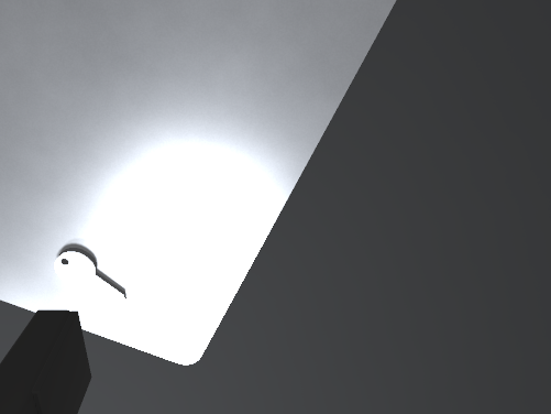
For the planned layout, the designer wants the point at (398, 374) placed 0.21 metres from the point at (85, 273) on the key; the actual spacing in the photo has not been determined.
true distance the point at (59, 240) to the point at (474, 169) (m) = 0.208
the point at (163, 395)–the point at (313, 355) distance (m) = 0.095
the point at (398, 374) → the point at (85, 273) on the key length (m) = 0.185
